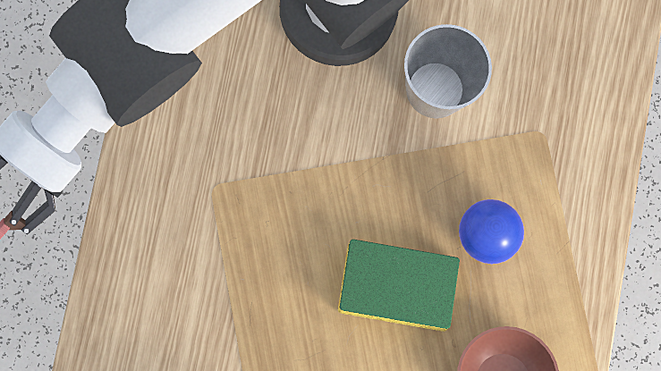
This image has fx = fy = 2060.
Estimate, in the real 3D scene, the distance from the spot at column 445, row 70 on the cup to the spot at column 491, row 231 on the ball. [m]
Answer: 0.2
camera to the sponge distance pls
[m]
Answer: 2.13
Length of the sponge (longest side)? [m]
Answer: 0.11
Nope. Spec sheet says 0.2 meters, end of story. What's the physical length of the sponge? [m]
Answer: 0.2
